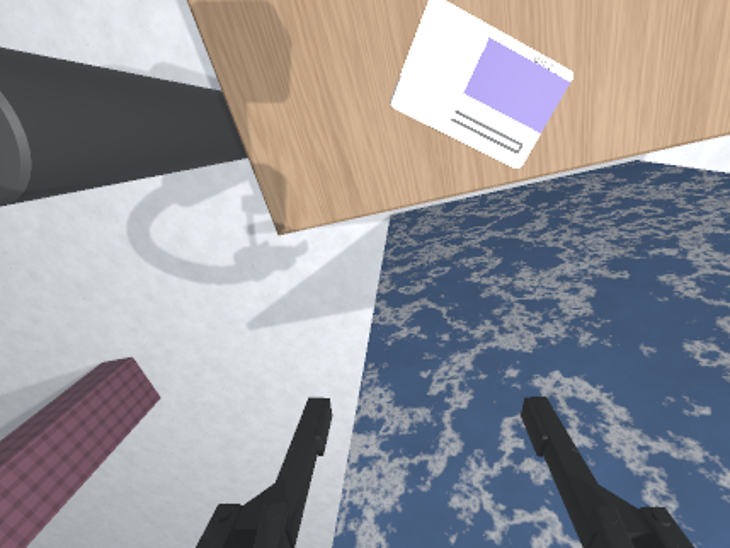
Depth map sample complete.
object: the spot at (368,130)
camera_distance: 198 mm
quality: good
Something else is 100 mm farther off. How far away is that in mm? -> 298
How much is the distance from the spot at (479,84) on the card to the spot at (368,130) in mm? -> 66
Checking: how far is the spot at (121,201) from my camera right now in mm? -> 1261
